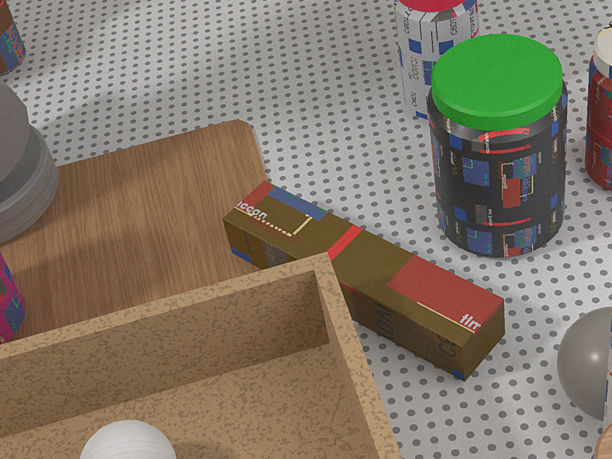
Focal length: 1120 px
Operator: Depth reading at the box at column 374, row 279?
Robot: 708 millimeters
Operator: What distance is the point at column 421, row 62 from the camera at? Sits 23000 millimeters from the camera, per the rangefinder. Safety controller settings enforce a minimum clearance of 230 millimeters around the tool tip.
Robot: That 23000 millimeters doesn't fit this picture. I'd estimate 815 millimeters.
